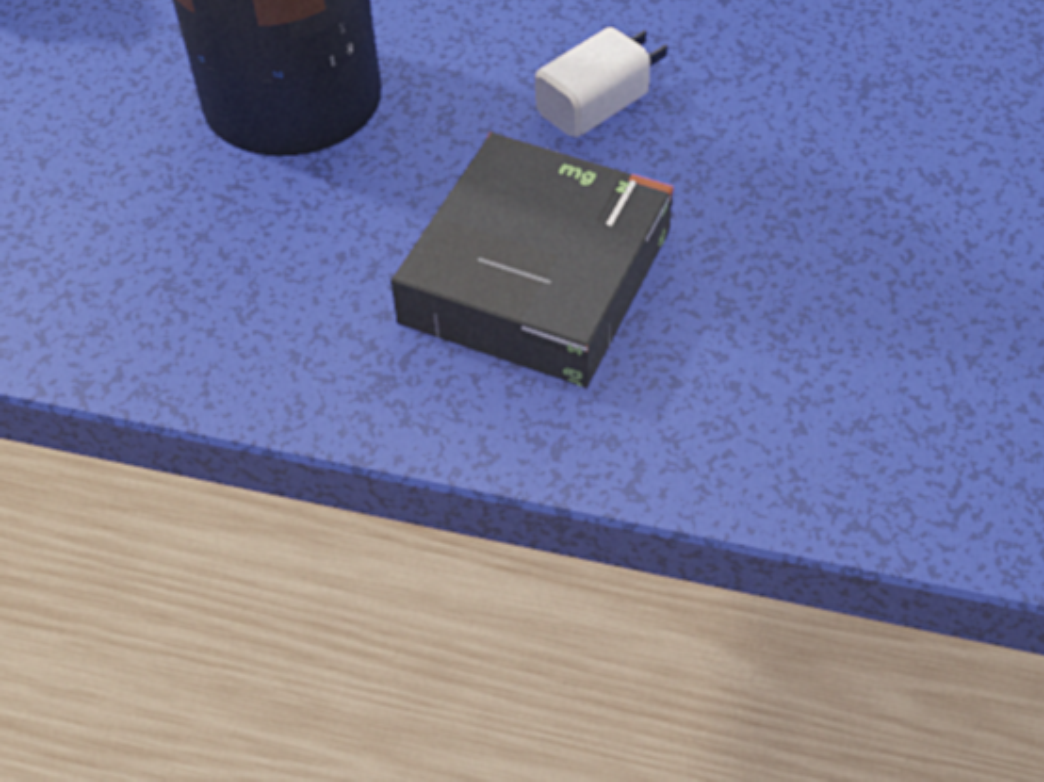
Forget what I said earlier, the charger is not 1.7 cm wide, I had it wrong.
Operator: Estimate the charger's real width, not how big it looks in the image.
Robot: 3.1 cm
